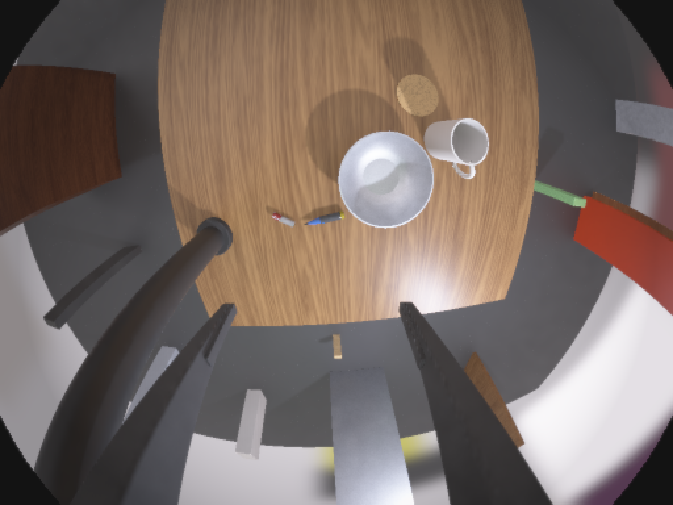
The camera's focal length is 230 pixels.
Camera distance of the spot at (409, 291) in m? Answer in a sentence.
Along the camera's viewing axis, the spot at (409, 291) is 0.594 m out.

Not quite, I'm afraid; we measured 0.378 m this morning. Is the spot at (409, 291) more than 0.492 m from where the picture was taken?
no

